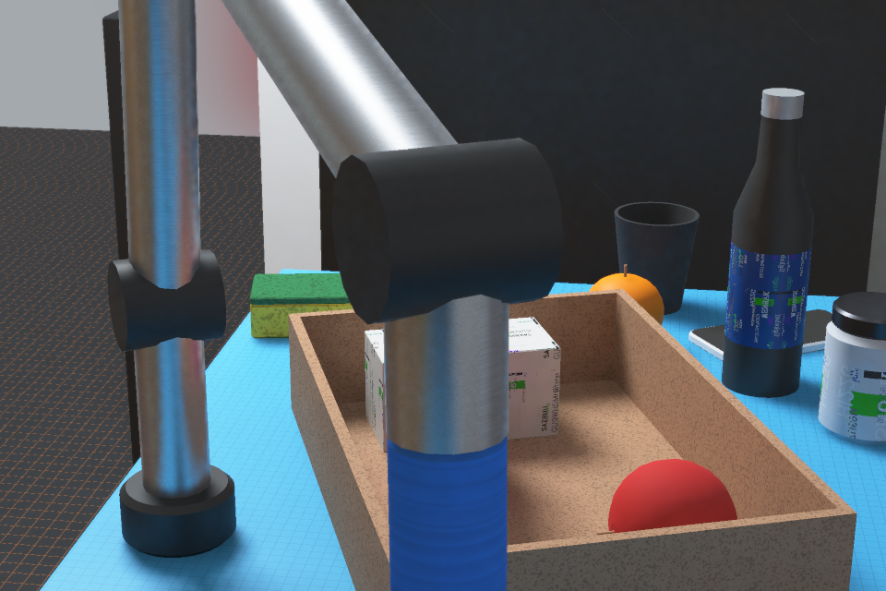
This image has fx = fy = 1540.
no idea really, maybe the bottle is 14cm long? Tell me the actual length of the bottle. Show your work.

Depth: about 114.9 cm
Endpoints: (760, 396), (783, 88)
Apparent size = sqrt((783 - 760)^2 + (396 - 88)^2) = 309 px
True size = depth * apparent size / focal length = 114.9 * 309 / 1540 = 23.1 cm
